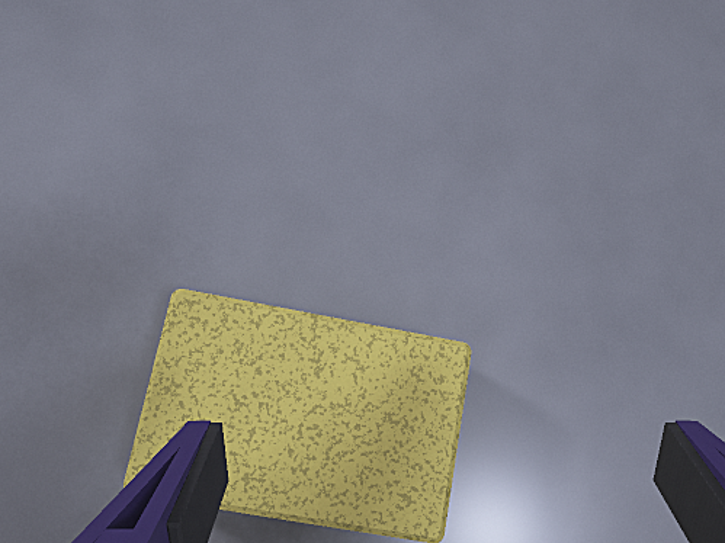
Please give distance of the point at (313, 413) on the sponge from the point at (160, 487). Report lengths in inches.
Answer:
4.3 inches.
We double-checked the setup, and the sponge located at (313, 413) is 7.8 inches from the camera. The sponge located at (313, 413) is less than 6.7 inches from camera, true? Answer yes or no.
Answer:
No.
